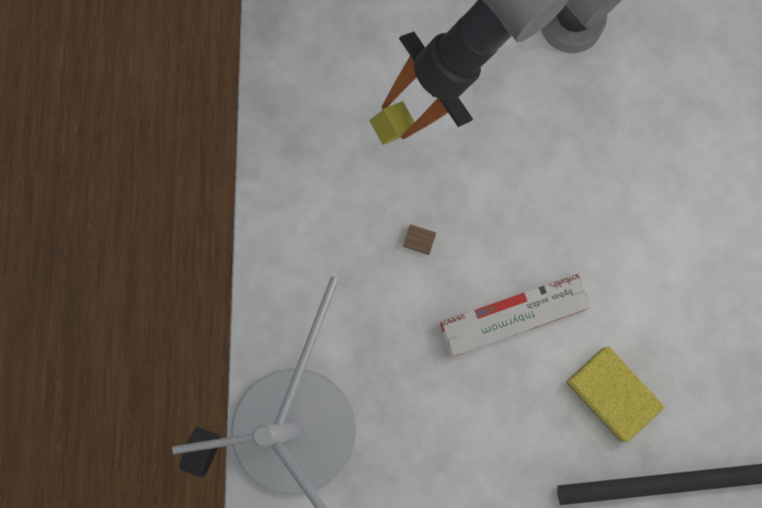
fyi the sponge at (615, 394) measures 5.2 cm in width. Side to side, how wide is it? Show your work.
Physical size = 5.2 cm (as stated)
There's nothing to calculate: the width is 5.2 cm.
